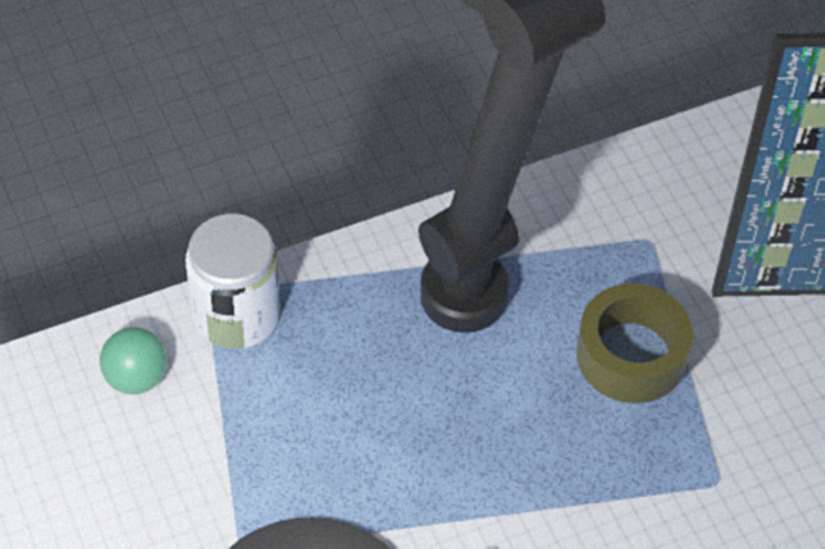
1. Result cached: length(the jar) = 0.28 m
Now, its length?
It's 0.28 m, as stated.
